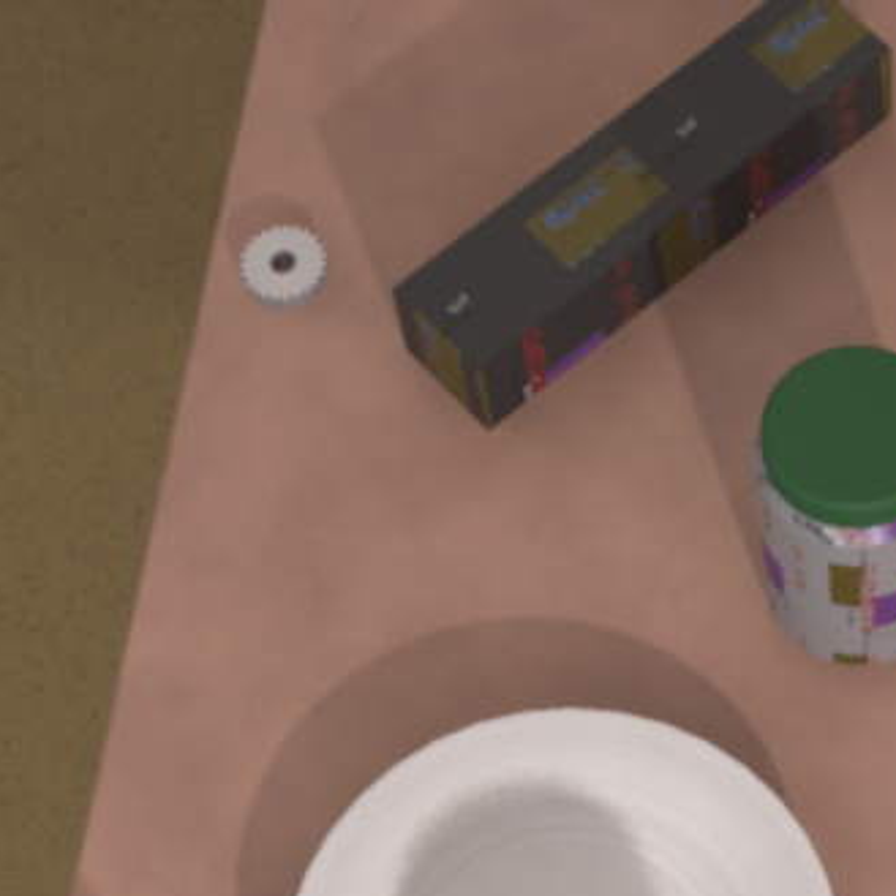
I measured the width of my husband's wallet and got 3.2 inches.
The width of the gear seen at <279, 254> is 1.2 inches.
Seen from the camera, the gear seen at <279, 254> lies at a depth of 52.3 inches.
